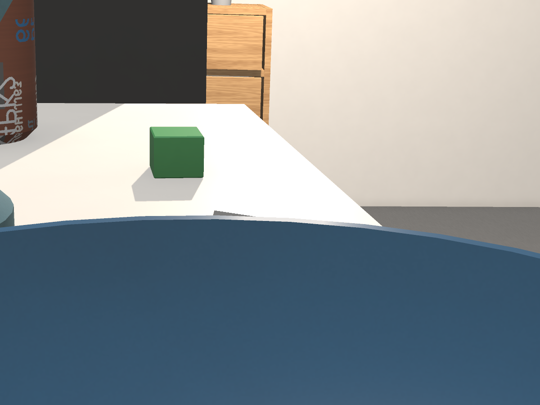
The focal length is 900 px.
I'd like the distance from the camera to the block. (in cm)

41.4 centimeters

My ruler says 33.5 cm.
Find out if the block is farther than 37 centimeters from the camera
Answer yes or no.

no

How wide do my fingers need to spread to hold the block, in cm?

2 centimeters

